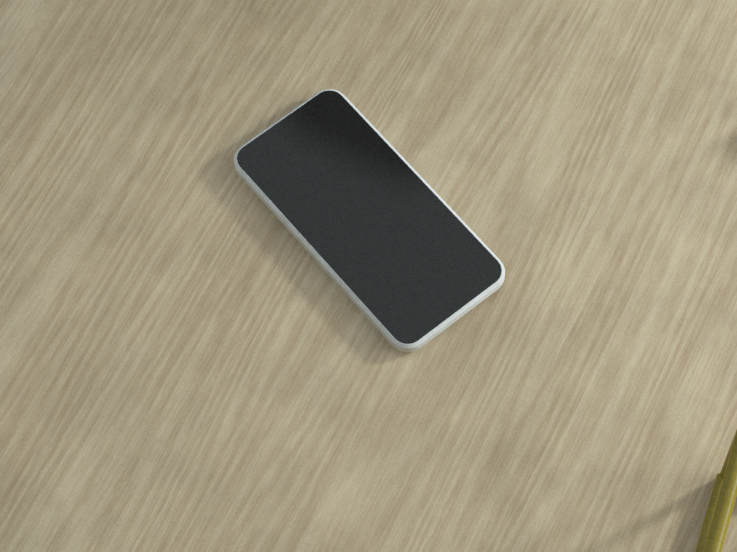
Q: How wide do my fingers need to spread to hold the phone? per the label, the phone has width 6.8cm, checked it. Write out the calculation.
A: Actual span = 6.8 cm (from the question)
No estimate is needed, so the answer is 6.8 cm.
